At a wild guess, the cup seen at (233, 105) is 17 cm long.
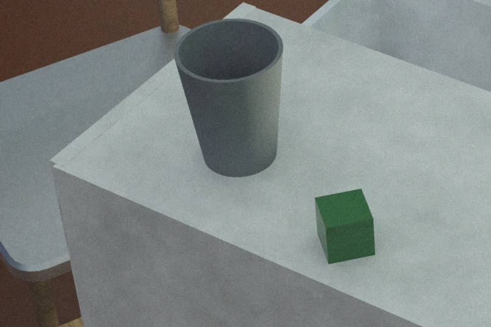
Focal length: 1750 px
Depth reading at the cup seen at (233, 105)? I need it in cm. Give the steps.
Actual span ~ 10.7 cm
Edges: (220, 174), (230, 18)
Apparent span = sqrt((230 - 220)**2 + (174 - 18)**2) = 156 px
Depth = focal length * actual span / apparent span = 1750 * 10.7 / 156 = 120.0 cm
